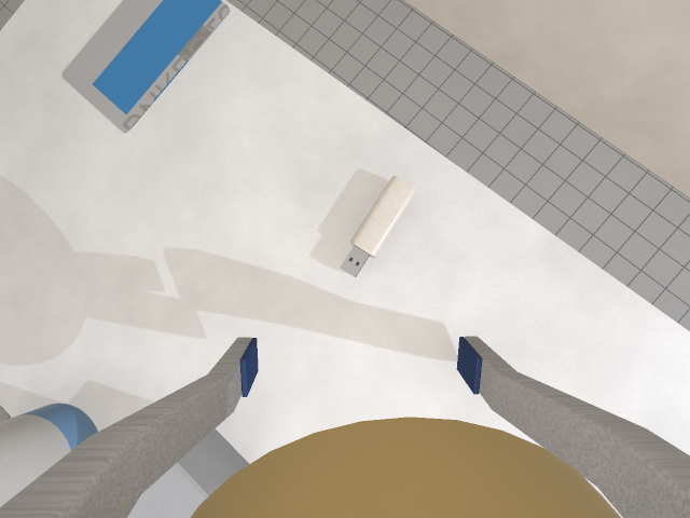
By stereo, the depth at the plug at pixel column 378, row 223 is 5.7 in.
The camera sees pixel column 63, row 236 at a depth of 6.8 in.
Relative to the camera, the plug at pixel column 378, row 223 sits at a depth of 5.7 in.
